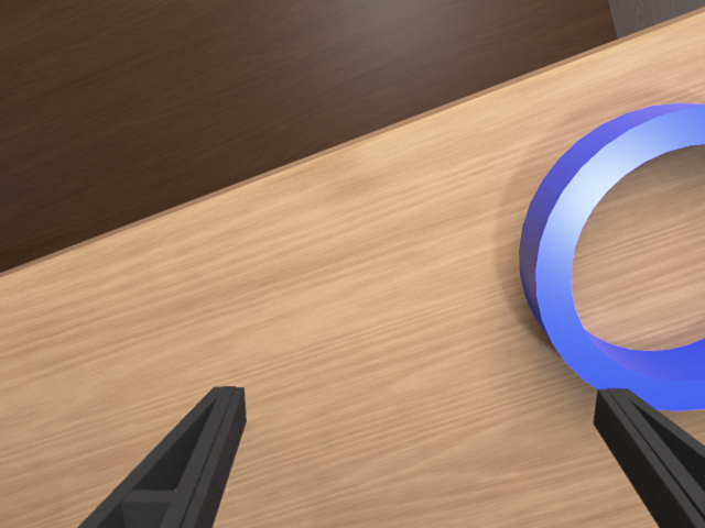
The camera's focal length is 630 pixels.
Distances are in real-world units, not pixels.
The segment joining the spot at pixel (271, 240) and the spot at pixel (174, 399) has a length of 3 inches.
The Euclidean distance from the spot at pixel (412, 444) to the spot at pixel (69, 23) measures 39 inches.
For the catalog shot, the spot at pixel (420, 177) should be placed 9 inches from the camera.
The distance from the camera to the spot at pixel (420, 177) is 8 inches.
